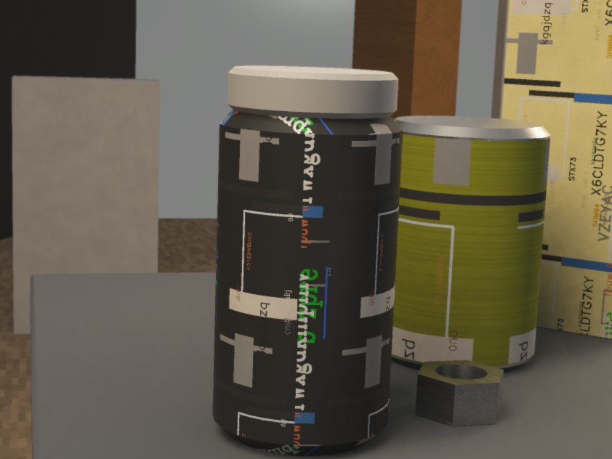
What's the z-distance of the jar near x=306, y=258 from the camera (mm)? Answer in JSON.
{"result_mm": 402}
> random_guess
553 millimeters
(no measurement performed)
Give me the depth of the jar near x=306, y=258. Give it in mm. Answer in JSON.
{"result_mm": 402}
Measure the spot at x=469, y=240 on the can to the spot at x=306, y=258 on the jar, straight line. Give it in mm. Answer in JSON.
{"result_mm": 131}
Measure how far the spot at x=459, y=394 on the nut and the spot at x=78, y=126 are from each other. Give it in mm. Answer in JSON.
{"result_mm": 2595}
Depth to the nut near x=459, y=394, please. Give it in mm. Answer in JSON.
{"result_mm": 455}
